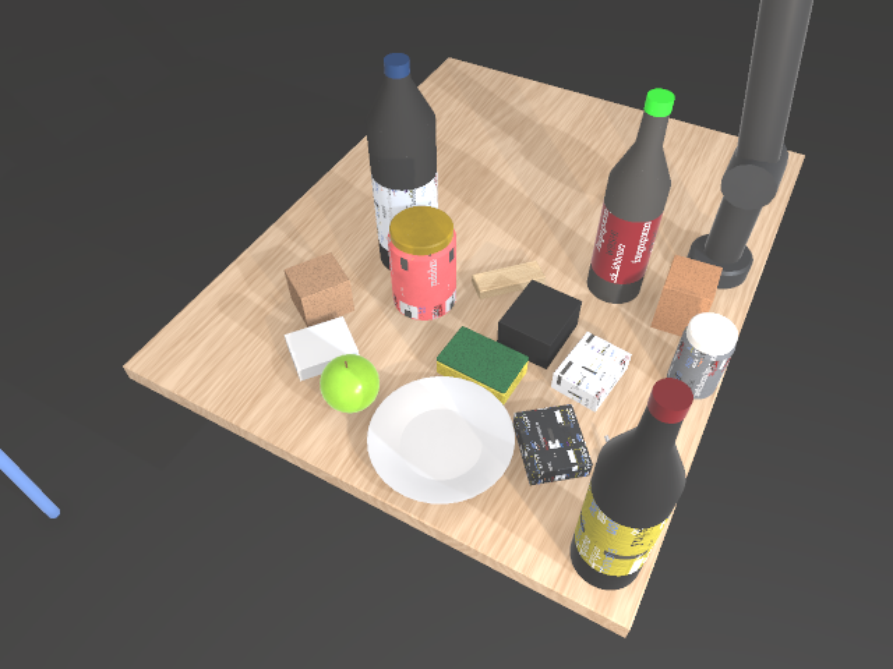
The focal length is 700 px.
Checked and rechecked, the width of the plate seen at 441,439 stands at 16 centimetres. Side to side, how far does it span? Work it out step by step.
Real span ≈ 16.0 cm (as stated)
No estimate is needed, so the answer is 16.0 cm.
